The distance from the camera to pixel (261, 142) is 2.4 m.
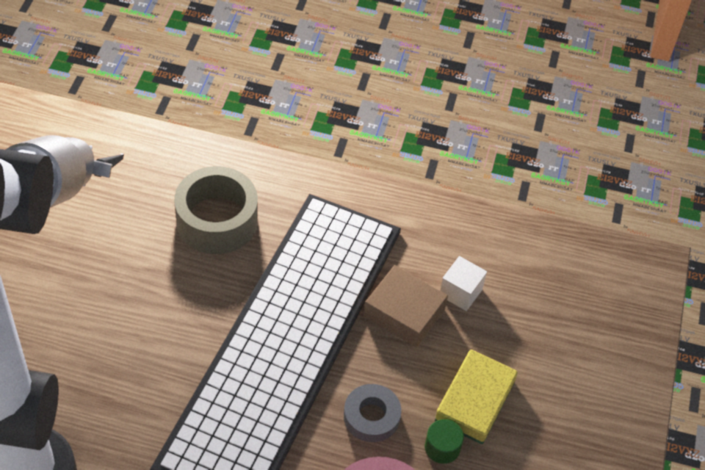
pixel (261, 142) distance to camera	2.4 m
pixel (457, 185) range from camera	2.4 m
